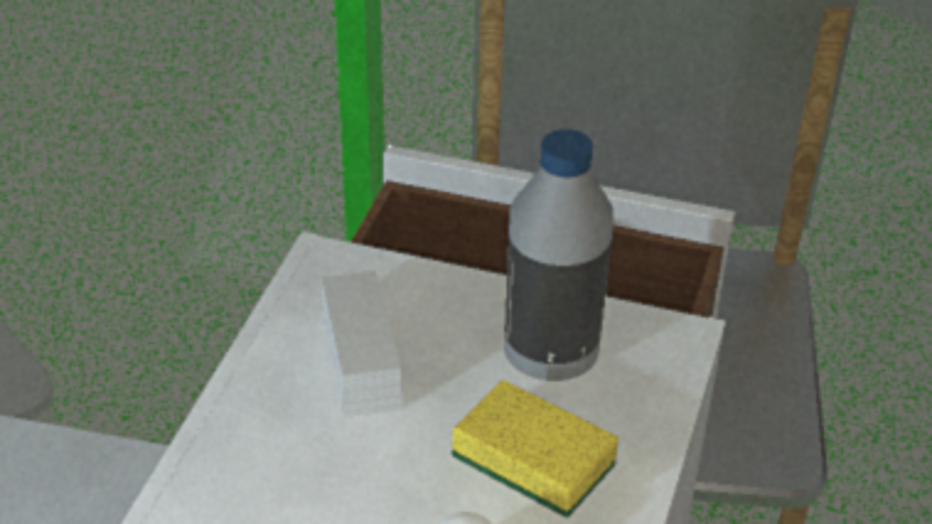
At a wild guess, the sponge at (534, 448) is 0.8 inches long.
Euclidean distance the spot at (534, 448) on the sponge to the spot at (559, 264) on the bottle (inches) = 4.4
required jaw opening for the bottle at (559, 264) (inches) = 2.3
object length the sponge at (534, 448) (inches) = 3.5
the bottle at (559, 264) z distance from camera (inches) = 35.9
